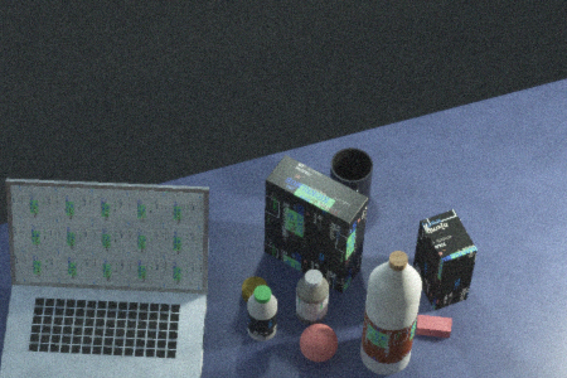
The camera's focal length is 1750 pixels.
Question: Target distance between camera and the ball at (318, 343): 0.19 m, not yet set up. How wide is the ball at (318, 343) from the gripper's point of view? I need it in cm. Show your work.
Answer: Distance ≈ 306.2 cm
Edge pixels: (300, 342), (337, 342)
Span in the image = 337 − 300 = 37 px
Real span = distance × span in the image ÷ focal length = 306.2 × 37 ÷ 1750 = 6.5 cm
